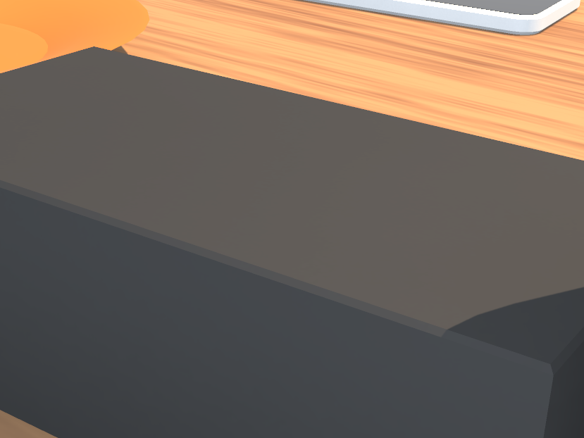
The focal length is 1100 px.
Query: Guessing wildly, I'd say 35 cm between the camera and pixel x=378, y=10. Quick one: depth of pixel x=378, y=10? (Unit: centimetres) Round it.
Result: 47 cm
